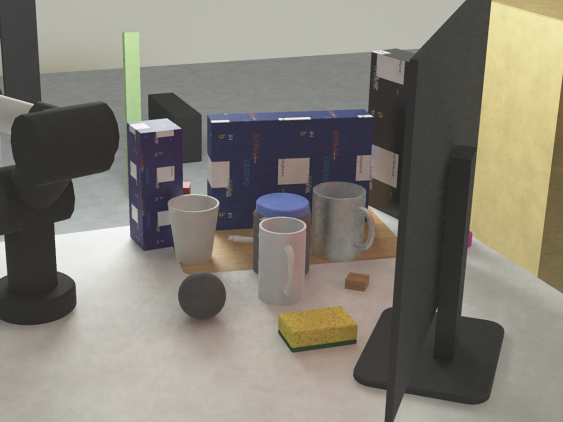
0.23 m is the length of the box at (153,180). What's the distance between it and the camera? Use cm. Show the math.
True size ≈ 23.0 cm (your figure)
Opposite edges: (154, 119), (158, 248)
Size in the image = √((158 − 154)² + (248 − 119)²) = 129 px
Focal length ≈ 1010 px
Distance = focal length × true size / size in the image = 1010 × 23.0 / 129 = 180.1 cm
